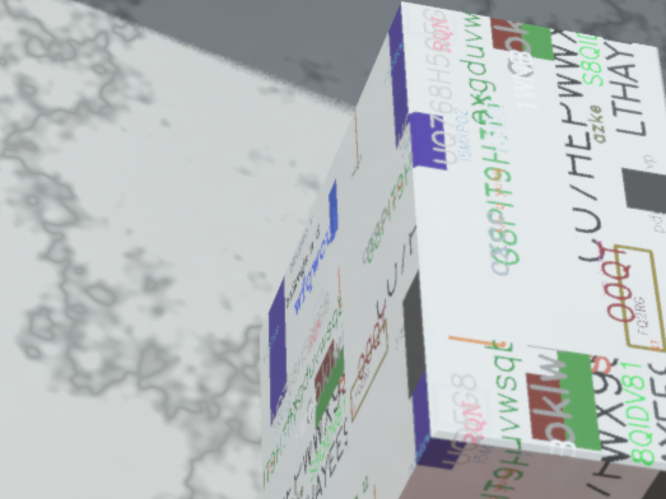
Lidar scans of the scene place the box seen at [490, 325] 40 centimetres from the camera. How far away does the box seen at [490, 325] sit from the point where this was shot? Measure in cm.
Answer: 40 centimeters
